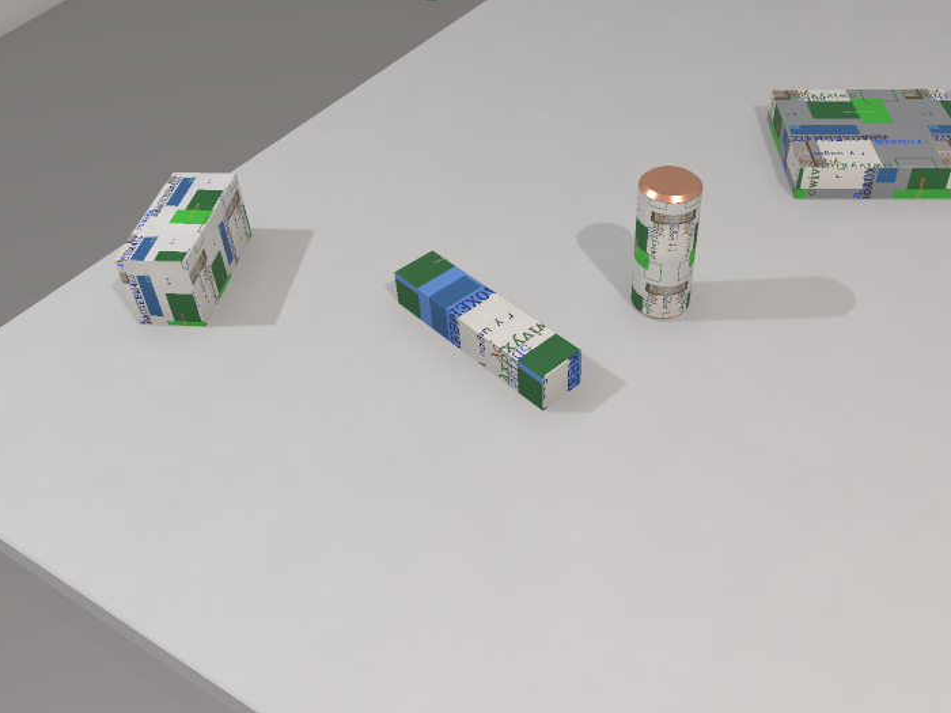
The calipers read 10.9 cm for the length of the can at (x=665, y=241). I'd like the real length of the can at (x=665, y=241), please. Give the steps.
True span ≈ 10.9 cm (your figure)
There's nothing to calculate: the length is 10.9 cm.
